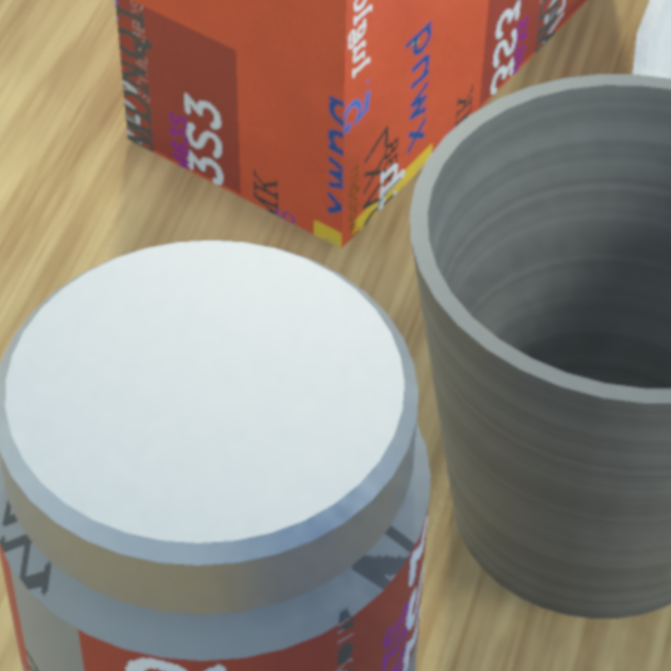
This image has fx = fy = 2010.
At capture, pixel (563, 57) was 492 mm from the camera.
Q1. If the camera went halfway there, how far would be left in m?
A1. 0.246 m

